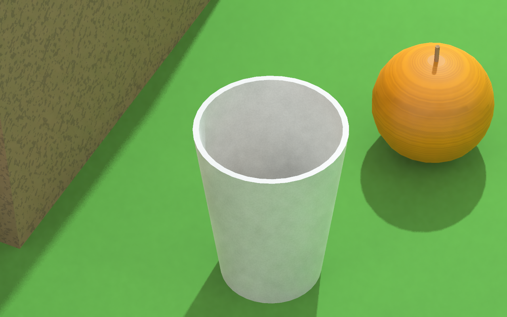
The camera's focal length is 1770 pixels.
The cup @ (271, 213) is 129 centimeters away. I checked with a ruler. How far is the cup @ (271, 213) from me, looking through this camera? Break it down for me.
Depth ≈ 129.0 cm (from the question)
There's nothing to calculate: the depth is 129.0 cm.
